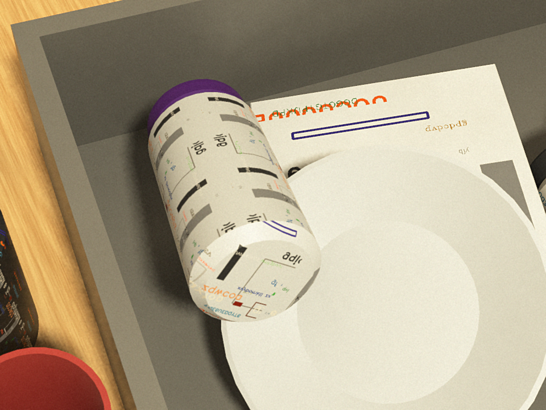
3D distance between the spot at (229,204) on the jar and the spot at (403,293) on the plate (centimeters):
12.3
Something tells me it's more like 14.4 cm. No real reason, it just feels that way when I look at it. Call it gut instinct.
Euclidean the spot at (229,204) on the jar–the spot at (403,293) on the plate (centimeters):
12.3
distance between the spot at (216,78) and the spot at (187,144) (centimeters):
15.3
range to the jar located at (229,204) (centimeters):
37.5
